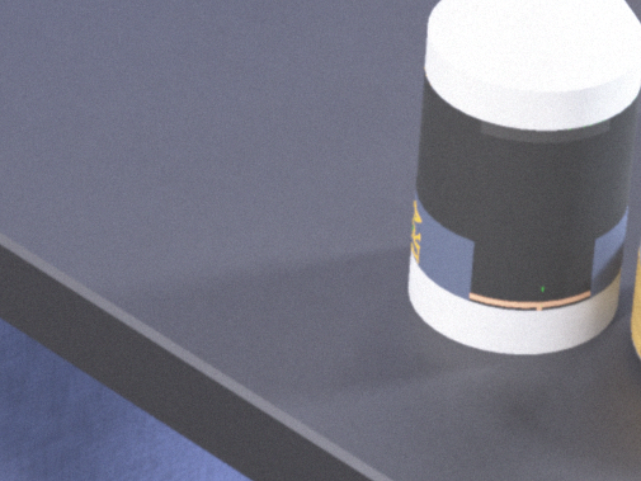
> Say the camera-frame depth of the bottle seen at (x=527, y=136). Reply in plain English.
Somewhere near 1.32 m.
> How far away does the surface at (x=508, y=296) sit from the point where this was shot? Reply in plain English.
About 1.35 m.
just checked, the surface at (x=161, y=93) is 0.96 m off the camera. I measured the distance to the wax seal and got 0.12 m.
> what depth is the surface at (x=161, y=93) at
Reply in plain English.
It's 0.96 m.
